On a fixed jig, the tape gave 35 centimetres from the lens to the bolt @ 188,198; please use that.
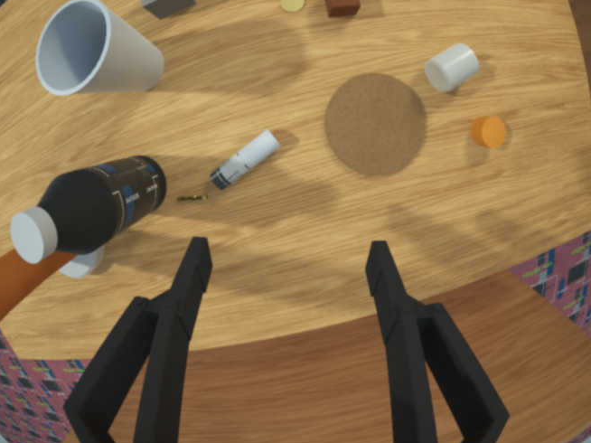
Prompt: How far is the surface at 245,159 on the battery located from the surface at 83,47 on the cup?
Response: The direct distance between the surface at 245,159 on the battery and the surface at 83,47 on the cup works out to 21.5 centimetres.

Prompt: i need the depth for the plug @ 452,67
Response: The depth of the plug @ 452,67 is 26.7 centimetres.

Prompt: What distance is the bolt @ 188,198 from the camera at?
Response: In camera coordinates, the bolt @ 188,198 has a depth of 35 centimetres.

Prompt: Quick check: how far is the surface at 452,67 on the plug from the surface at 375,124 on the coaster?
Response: The Euclidean distance from the surface at 452,67 on the plug to the surface at 375,124 on the coaster measures 10.9 centimetres.

